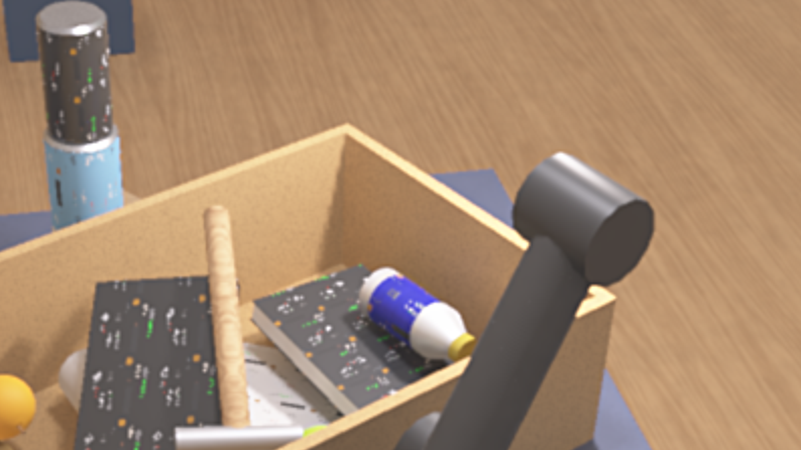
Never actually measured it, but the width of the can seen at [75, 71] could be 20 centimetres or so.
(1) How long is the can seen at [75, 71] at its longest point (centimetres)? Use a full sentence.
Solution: The span of the can seen at [75, 71] along its longest direction is 13 centimetres.
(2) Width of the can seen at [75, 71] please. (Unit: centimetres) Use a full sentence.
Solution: The span of the can seen at [75, 71] from edge to edge is 7 centimetres.
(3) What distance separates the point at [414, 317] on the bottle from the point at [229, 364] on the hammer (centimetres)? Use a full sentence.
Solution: A string stretched from the point at [414, 317] on the bottle to the point at [229, 364] on the hammer would measure 22 centimetres.
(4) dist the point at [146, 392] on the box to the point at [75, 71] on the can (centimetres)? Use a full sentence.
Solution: The vector from the point at [146, 392] on the box to the point at [75, 71] on the can has a length of 32 centimetres.
